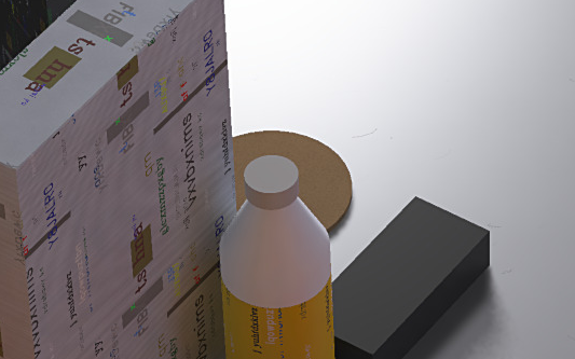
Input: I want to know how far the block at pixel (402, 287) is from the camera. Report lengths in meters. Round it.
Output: 2.8
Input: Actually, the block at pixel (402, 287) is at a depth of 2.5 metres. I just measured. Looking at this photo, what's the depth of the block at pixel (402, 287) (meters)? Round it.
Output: 2.5
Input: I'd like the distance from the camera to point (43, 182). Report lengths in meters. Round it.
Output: 2.2
